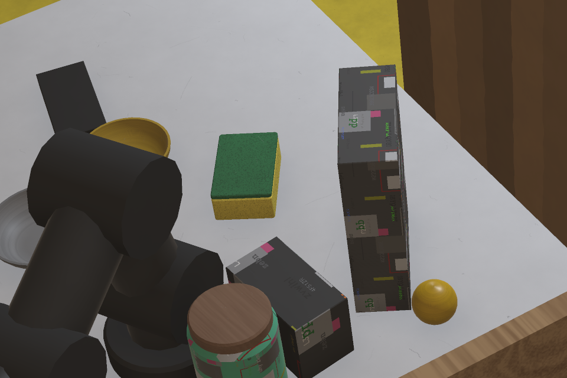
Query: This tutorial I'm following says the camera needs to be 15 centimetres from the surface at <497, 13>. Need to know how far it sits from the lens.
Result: 213 centimetres
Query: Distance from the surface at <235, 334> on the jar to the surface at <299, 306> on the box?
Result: 11 centimetres
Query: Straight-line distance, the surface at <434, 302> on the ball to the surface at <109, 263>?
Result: 36 centimetres
